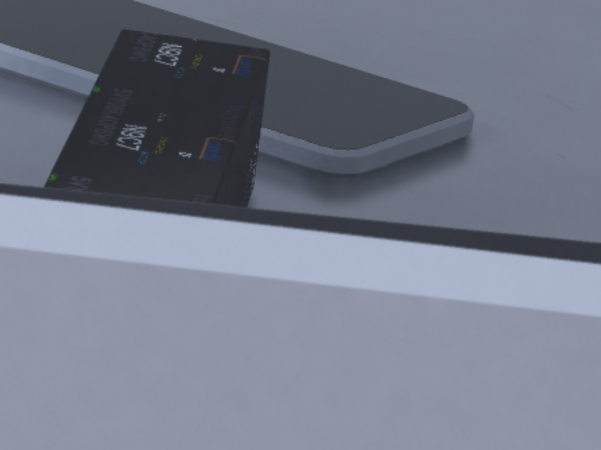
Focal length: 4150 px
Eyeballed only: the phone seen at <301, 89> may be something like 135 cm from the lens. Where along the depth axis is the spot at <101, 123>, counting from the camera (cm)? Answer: 106.4 centimeters
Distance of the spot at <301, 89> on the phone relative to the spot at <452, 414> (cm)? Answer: 70.8 centimeters
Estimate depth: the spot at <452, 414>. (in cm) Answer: 52.2 centimeters
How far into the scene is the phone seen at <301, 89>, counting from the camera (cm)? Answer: 122.7 centimeters
